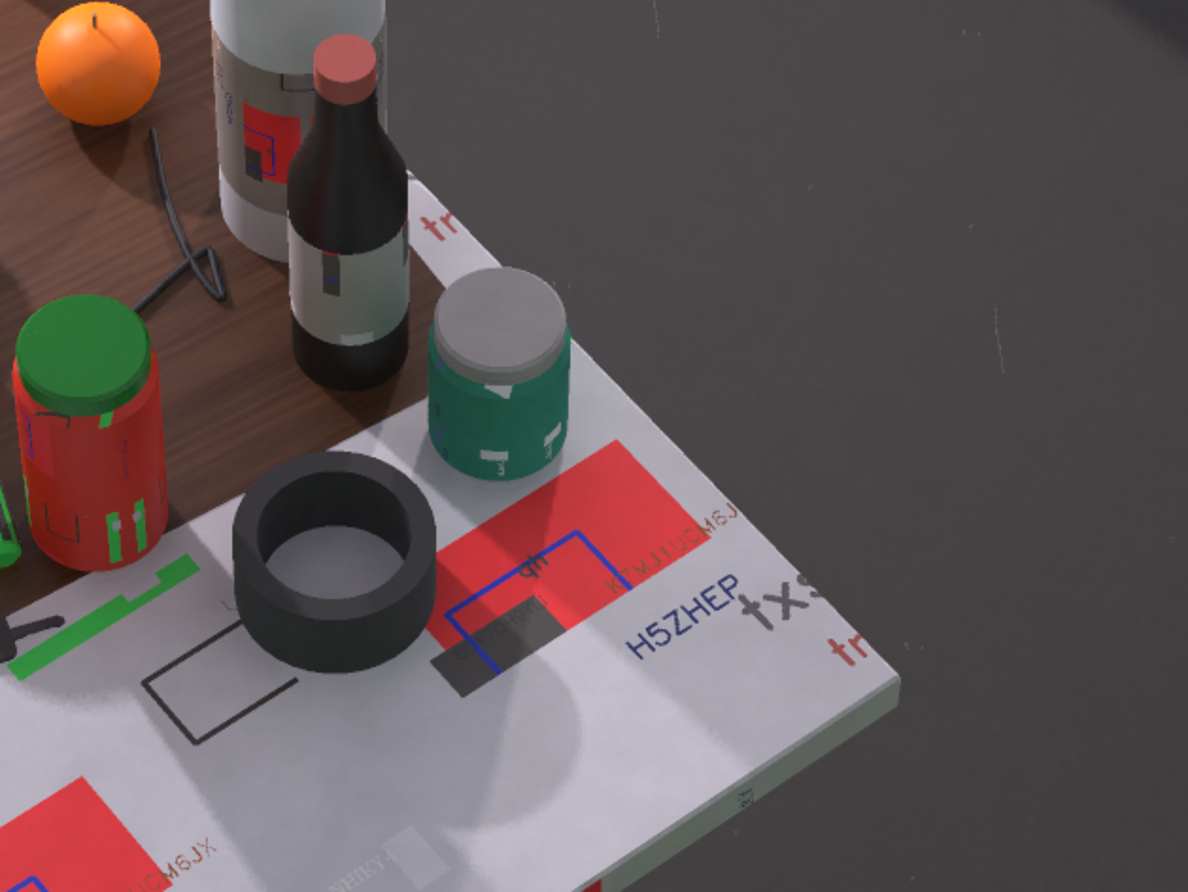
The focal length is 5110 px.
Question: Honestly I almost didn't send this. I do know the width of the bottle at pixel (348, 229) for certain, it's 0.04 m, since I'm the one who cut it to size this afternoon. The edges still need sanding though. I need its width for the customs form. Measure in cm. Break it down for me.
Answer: Actual size = 4.0 cm (as stated)
There's nothing to calculate: the width is 4.0 cm.
